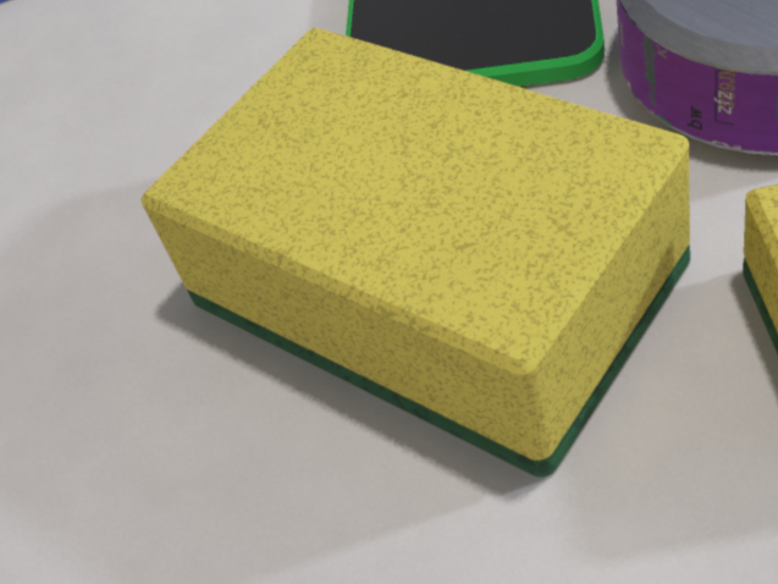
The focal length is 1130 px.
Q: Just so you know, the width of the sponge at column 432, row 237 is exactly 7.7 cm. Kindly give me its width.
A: 7.7 cm
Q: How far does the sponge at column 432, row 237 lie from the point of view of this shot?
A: 23.3 cm
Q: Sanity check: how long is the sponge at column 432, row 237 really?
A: 11.1 cm
